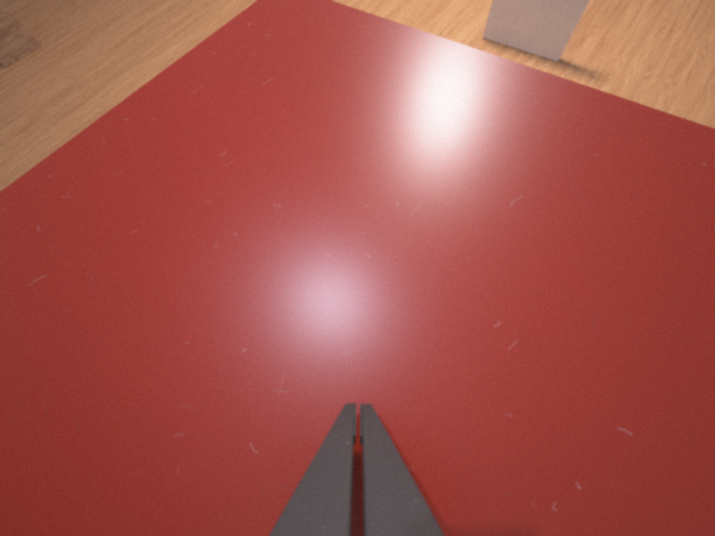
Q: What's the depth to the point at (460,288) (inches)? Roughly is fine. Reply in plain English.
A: The camera is 7in from the point at (460,288).
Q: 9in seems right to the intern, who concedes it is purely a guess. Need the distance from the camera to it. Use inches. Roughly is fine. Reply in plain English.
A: The camera is 7in from the point at (460,288).
